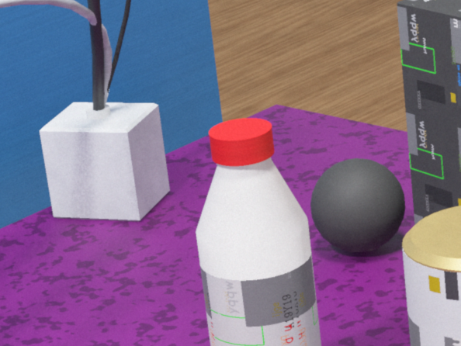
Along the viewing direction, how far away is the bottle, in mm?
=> About 926 mm
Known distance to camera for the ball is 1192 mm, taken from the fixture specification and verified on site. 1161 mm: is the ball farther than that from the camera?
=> Yes
